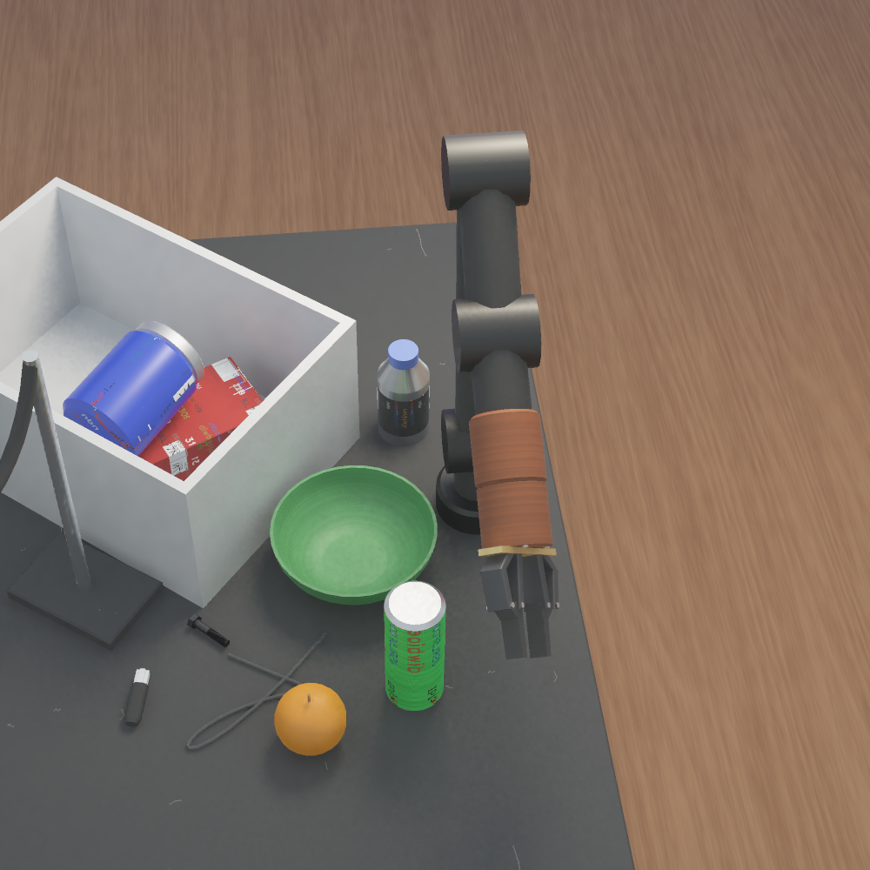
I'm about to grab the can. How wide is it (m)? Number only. 0.05
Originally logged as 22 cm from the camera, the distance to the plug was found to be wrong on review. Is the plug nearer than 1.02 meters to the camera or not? no
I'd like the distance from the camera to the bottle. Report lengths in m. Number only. 1.69
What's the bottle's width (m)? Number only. 0.05
